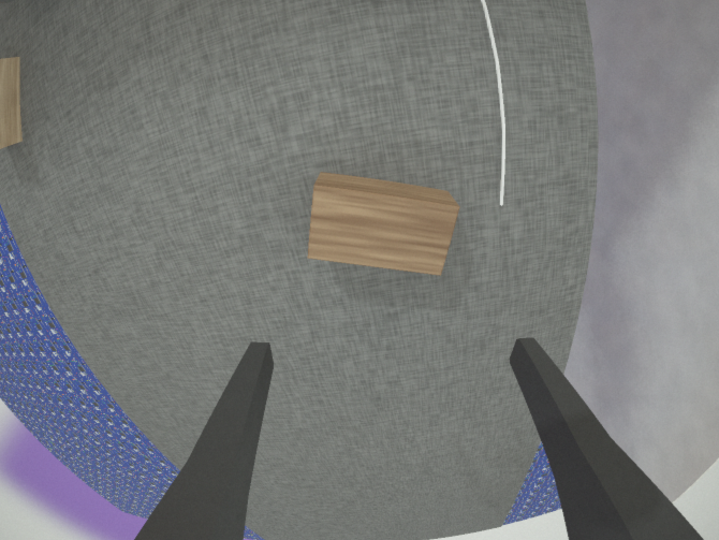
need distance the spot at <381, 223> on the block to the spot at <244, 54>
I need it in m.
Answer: approximately 0.182 m
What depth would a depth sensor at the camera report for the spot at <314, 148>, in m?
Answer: approximately 0.274 m
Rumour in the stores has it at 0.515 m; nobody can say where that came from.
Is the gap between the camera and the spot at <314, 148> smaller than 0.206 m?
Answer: no
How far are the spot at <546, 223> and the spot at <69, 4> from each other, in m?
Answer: approximately 0.542 m
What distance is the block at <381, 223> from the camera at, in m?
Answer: approximately 0.261 m
